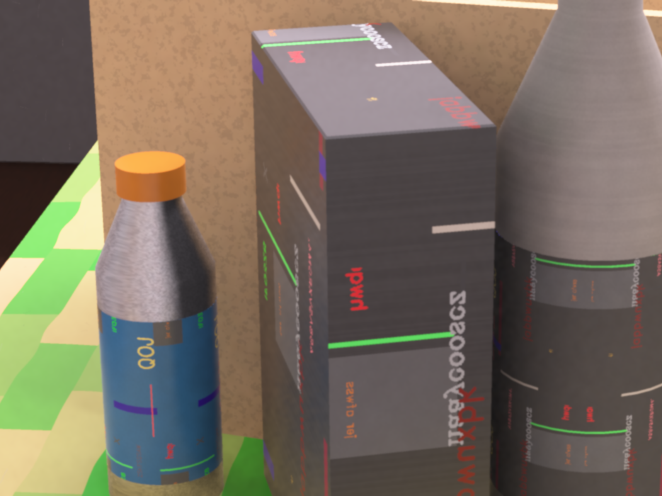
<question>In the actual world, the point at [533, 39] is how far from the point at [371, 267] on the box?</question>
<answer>16.7 cm</answer>
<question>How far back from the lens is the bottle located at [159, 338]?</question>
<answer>78.8 cm</answer>
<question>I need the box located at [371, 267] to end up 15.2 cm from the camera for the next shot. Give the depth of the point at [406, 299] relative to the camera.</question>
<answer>66.3 cm</answer>
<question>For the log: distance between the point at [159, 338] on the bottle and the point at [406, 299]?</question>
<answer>16.2 cm</answer>
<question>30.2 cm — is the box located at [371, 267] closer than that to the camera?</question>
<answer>no</answer>
